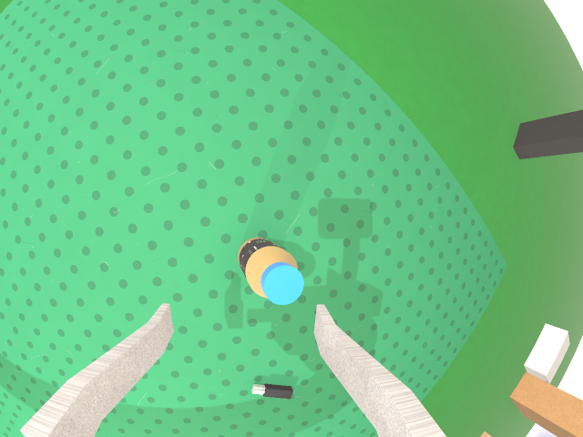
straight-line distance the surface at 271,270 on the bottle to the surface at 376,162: 230 millimetres
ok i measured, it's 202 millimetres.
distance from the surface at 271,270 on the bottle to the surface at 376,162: 202 millimetres
